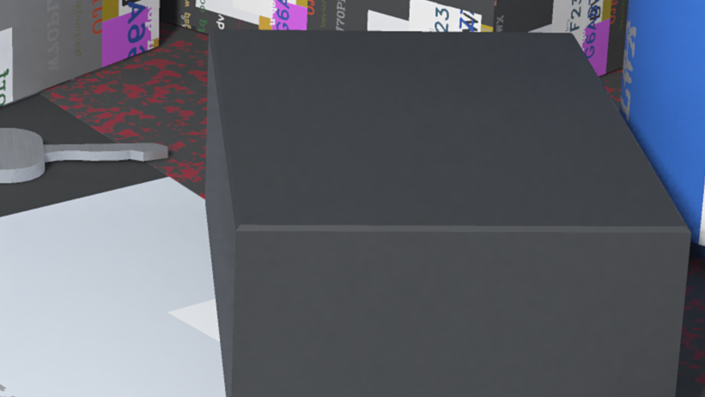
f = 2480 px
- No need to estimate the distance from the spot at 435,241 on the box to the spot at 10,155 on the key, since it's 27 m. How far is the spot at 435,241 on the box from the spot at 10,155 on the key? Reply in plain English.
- 27 m can't be right. It looks like about 0.16 m.
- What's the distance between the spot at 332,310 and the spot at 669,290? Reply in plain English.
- Looks like 0.058 m.
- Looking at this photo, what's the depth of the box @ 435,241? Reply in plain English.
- Around 0.421 m.
